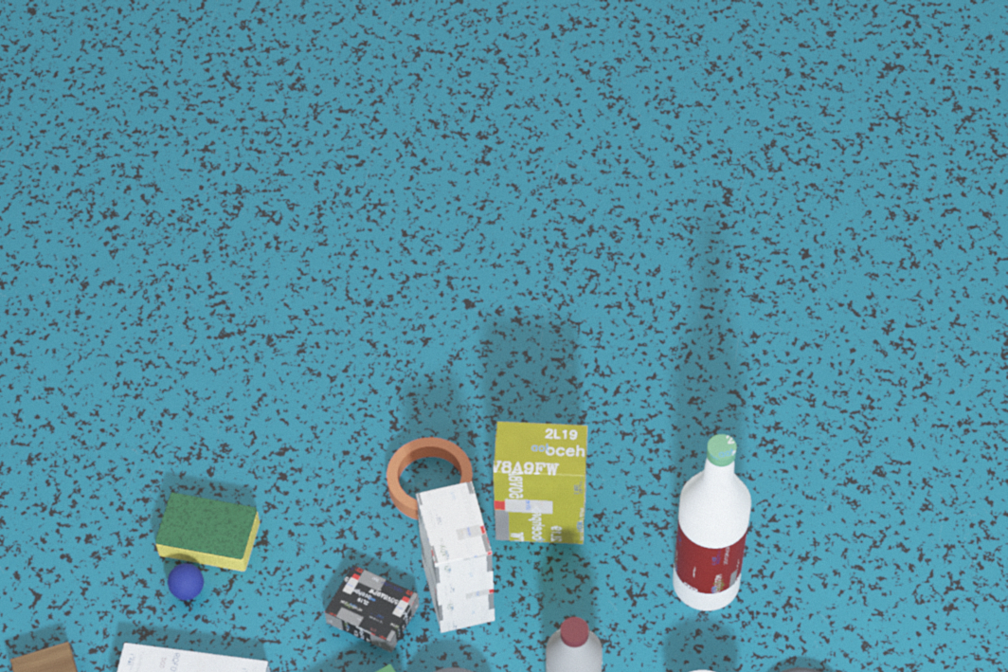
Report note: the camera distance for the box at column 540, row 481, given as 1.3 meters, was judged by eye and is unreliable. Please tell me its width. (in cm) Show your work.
Distance ≈ 269.3 cm
Opposite edges: (494, 480), (585, 484)
Apparent size = sqrt((585 - 494)^2 + (484 - 480)^2) = 91 px
Focal length ≈ 2420 px
Physical size = distance * apparent size / focal length = 269.3 * 91 / 2420 = 10.1 cm
